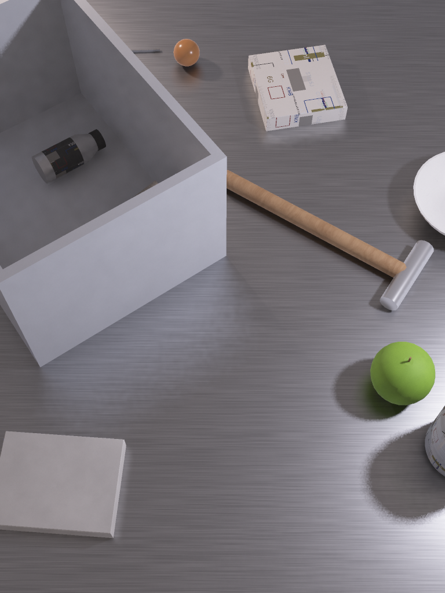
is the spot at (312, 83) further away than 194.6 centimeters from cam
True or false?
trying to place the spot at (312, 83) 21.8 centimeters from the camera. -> False.
